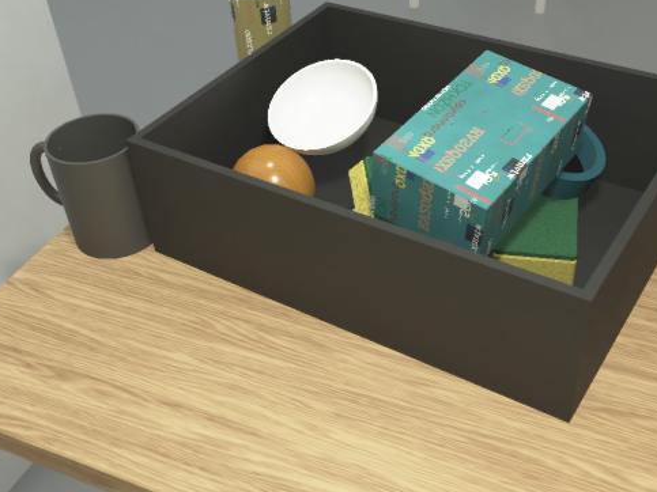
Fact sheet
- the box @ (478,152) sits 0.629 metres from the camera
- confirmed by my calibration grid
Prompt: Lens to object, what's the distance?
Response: 0.629 metres

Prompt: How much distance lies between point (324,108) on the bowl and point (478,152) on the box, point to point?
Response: approx. 0.231 metres

